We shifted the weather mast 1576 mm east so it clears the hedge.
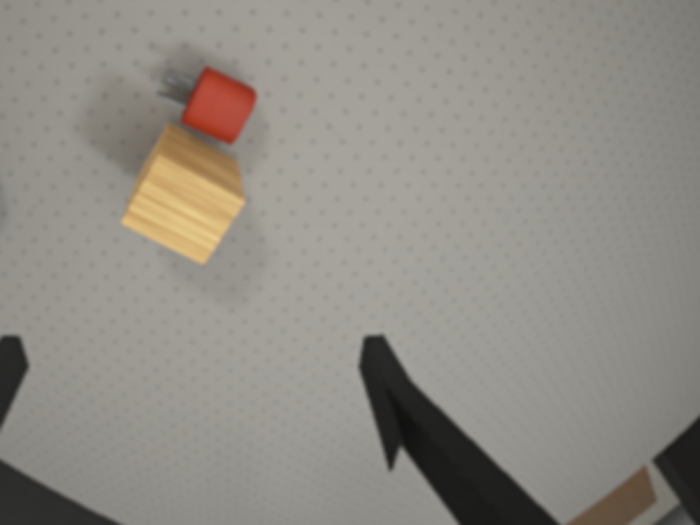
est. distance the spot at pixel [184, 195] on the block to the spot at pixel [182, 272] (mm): 92
